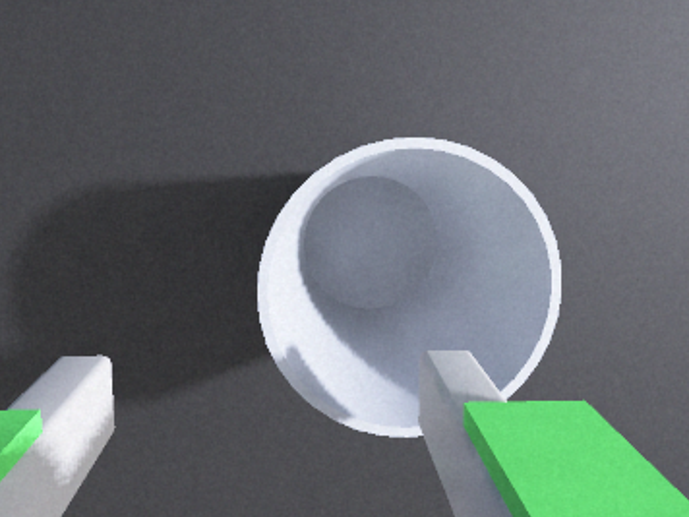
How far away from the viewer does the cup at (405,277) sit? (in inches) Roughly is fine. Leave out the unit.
11

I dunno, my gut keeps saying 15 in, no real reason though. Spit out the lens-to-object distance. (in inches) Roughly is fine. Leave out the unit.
11

